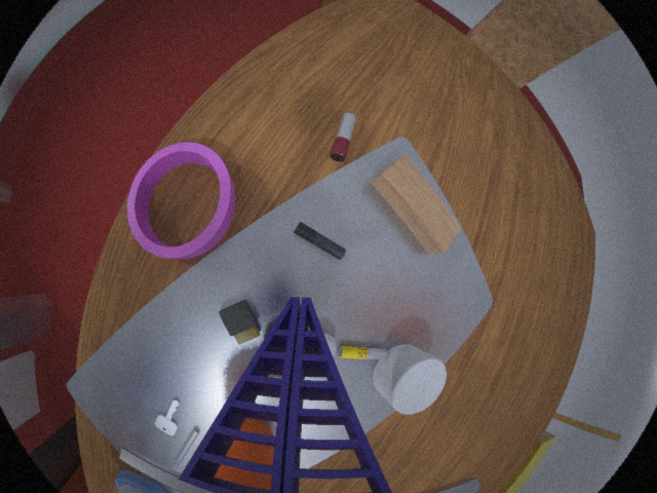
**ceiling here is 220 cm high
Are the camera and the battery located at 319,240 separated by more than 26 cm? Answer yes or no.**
No

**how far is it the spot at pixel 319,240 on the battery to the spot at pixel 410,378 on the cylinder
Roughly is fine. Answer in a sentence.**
I'd say 14 cm.

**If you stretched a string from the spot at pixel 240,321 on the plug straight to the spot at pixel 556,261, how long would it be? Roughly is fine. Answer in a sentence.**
That's roughly 57 cm.

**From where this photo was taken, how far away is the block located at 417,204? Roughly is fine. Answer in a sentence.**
The block located at 417,204 sits about 19 cm away.

